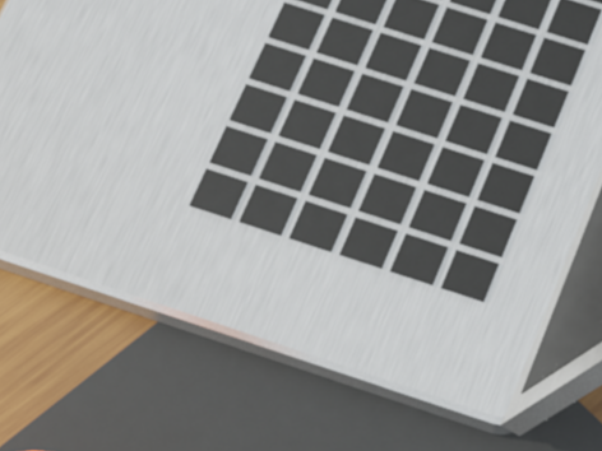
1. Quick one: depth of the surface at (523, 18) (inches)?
about 41.3 inches
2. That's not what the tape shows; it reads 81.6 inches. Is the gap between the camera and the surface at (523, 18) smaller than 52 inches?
no
